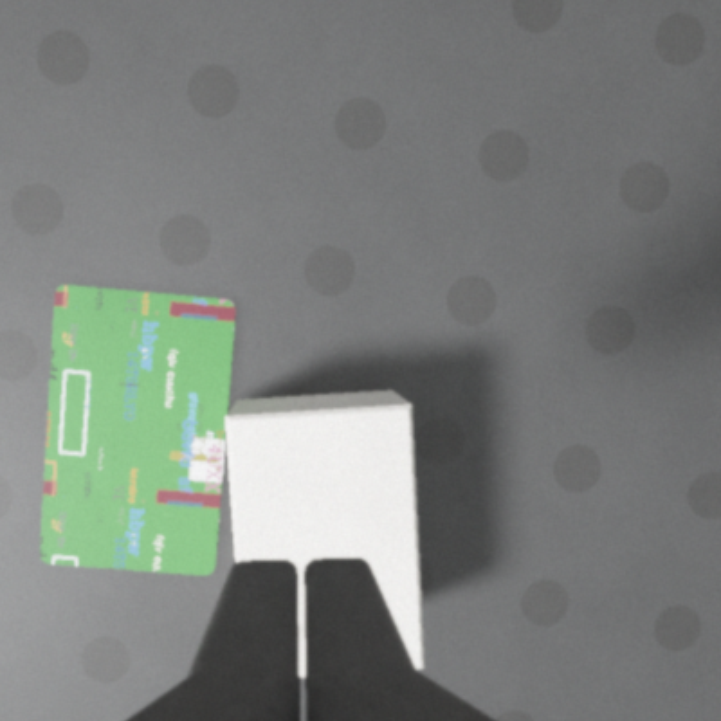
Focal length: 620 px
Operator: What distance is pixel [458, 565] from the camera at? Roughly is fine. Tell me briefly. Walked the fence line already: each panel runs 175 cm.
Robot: Seen from the camera, pixel [458, 565] lies at a depth of 20 cm.
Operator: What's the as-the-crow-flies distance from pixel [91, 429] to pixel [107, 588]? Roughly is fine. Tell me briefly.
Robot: Straight-line distance, pixel [91, 429] to pixel [107, 588]: 5 cm.
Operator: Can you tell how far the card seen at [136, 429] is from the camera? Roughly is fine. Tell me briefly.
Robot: In camera coordinates, the card seen at [136, 429] has a depth of 19 cm.
